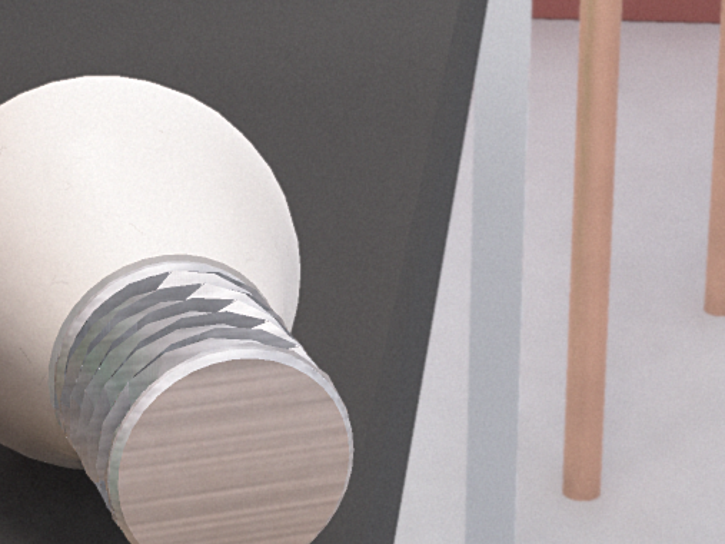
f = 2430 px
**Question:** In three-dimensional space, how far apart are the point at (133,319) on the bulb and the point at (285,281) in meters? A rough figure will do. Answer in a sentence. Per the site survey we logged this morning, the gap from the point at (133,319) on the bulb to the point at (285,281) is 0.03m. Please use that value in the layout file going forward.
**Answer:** It's 0.03m, as stated.

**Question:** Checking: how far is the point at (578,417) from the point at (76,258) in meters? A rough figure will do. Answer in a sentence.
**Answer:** It comes to 1.34m.

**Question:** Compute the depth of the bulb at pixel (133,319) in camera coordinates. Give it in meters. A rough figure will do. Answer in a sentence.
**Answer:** The camera is 0.22m from the bulb at pixel (133,319).

